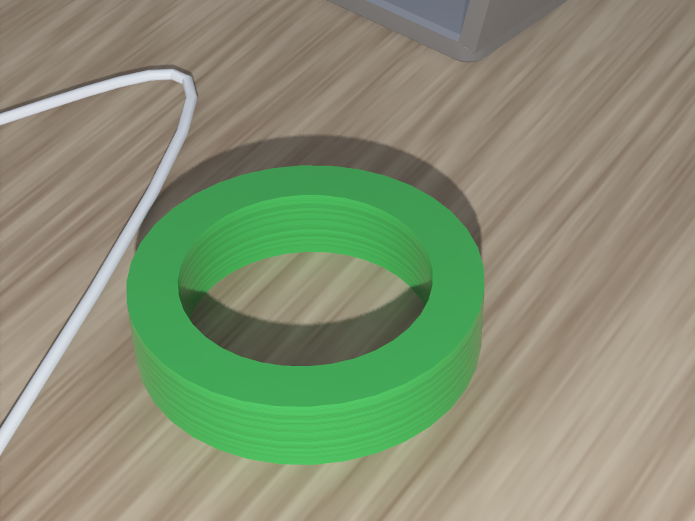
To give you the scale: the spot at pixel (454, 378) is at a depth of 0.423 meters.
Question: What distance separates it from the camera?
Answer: 0.423 meters

